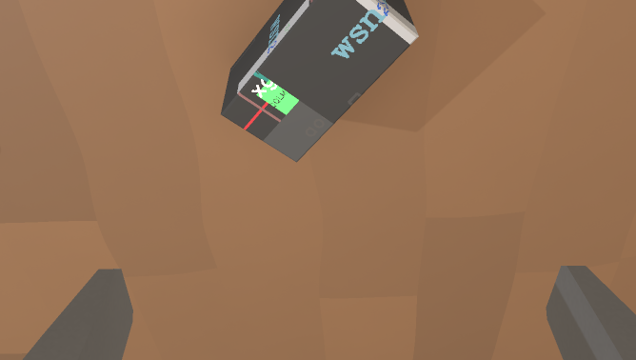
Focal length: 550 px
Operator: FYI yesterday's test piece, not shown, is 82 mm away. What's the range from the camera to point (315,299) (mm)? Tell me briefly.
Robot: Estimated at 338 mm.
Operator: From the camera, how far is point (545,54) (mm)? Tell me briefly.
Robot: Somewhere near 242 mm.
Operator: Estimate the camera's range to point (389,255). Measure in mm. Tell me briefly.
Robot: Around 316 mm.
